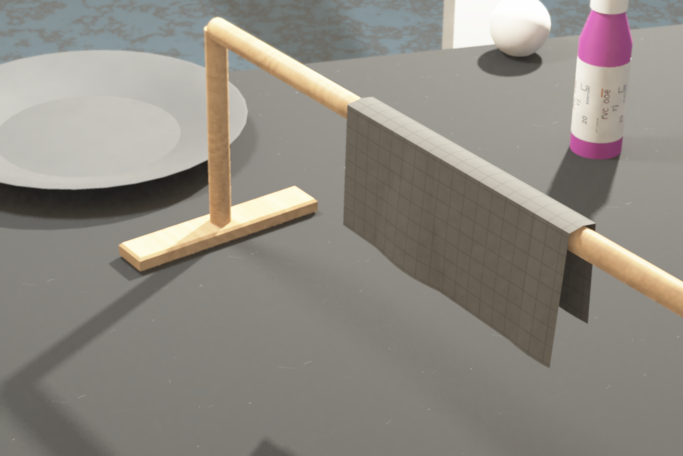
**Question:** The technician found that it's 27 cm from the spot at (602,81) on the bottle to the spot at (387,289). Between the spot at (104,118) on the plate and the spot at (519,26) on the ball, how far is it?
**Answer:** Approximately 37 cm

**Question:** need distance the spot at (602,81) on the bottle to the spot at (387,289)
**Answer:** 27 cm

